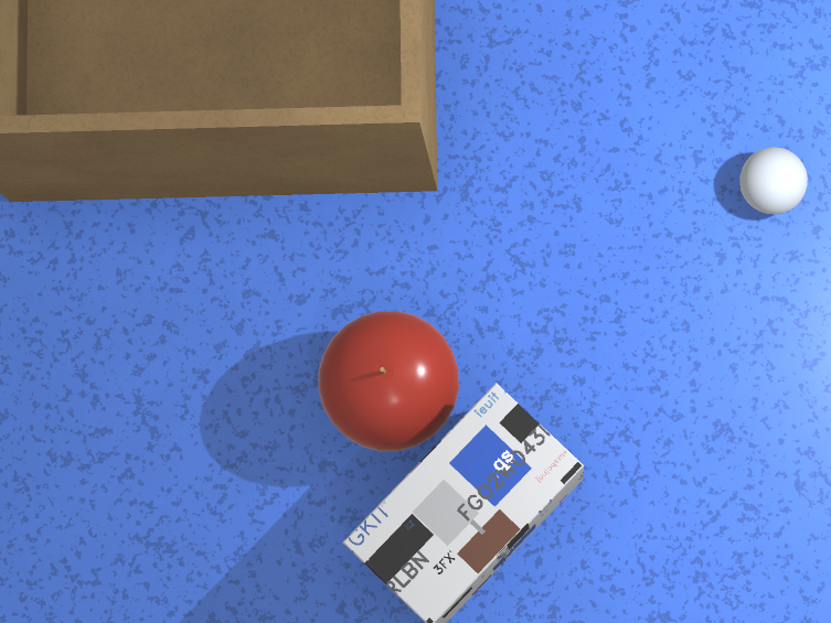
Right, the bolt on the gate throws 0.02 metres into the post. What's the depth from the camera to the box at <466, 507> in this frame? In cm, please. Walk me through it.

Real size ≈ 12.2 cm
Opposite edges: (390, 587), (543, 428)
Size in pixels = √((543 - 390)² + (587 - 428)²) = 221 px
Focal length ≈ 2320 px
Distance from the camera = focal length × real size / size in pixels = 2320 × 12.2 / 221 = 128.1 cm
